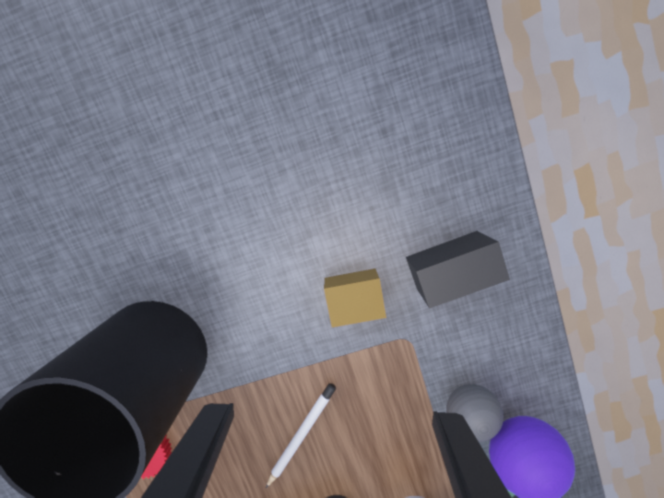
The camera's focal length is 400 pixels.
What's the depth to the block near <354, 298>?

268 mm.

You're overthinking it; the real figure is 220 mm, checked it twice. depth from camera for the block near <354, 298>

220 mm.

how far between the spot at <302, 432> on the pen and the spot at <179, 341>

101 mm.

